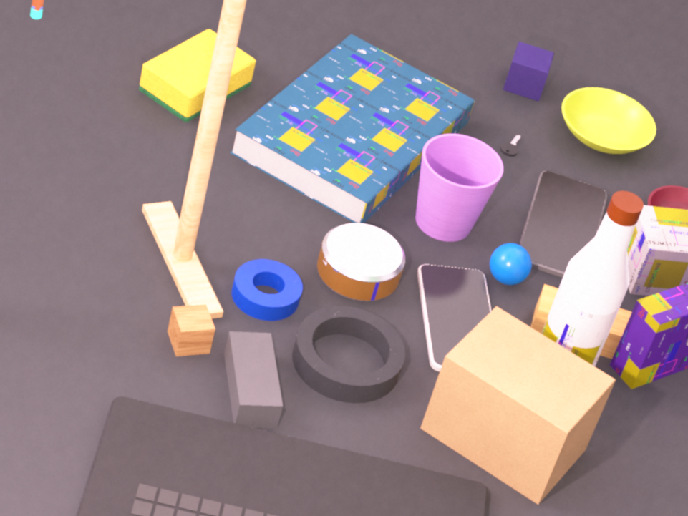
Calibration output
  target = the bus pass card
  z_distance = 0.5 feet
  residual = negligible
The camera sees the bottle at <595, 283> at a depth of 5.9 feet.
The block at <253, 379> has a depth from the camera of 5.9 feet.
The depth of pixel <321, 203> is 6.7 feet.
